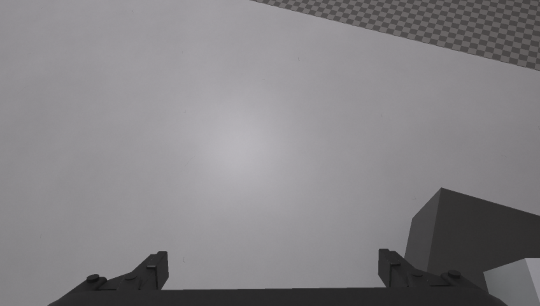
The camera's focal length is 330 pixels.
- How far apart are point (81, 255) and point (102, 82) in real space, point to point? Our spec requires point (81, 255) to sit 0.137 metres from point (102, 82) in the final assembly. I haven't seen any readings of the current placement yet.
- Around 0.177 metres.
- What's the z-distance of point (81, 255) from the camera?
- Around 0.259 metres.
